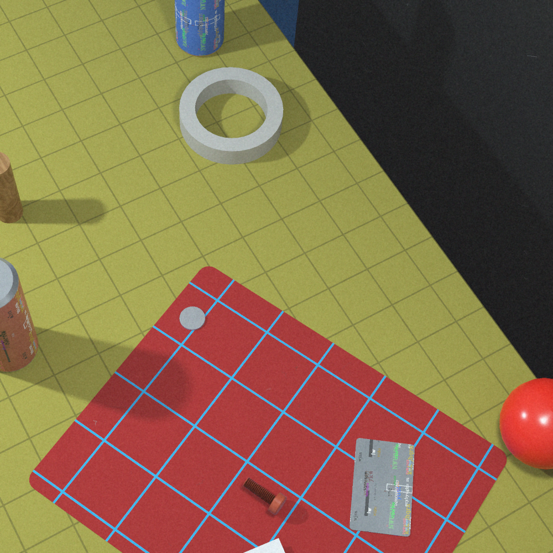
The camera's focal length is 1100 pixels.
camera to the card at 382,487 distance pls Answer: 39.1 inches
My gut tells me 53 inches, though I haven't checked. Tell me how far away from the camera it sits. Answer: 39.1 inches
